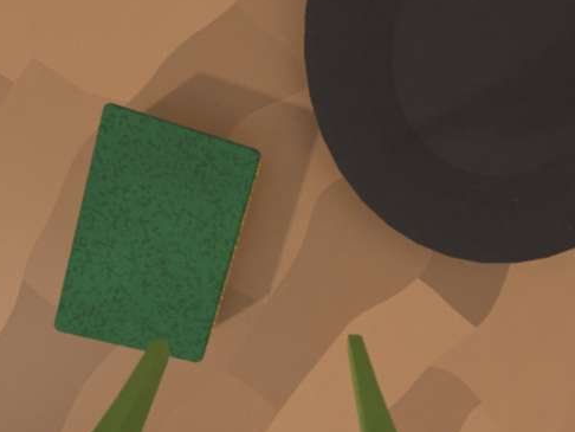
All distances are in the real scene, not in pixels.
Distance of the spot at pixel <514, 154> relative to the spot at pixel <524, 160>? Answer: around 0.7cm
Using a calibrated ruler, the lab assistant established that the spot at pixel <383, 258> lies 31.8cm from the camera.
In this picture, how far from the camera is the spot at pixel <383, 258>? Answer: 31.8cm
